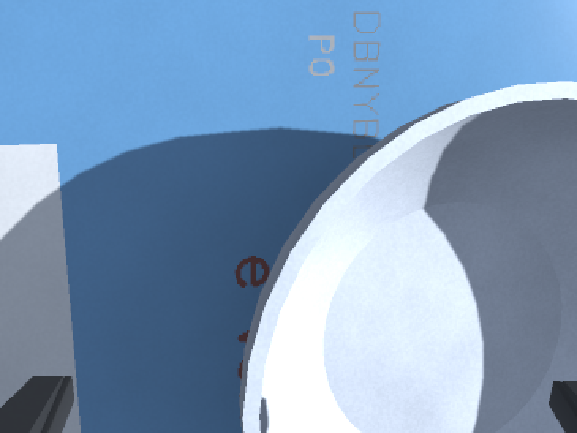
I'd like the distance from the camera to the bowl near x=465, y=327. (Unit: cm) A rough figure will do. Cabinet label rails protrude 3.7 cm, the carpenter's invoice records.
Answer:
18
